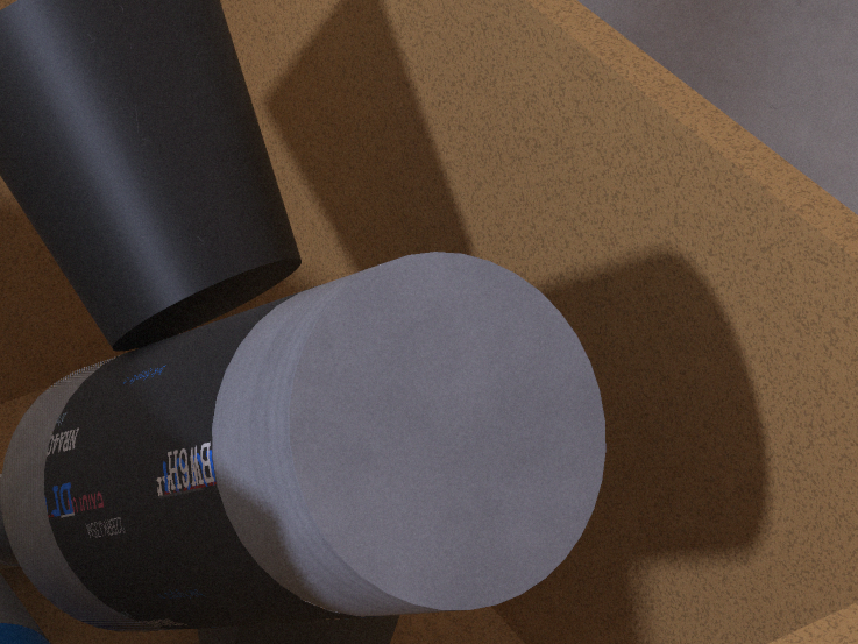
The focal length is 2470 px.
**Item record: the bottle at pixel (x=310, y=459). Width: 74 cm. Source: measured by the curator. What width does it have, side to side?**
That 74 cm doesn't fit this picture. I'd estimate 74 mm.

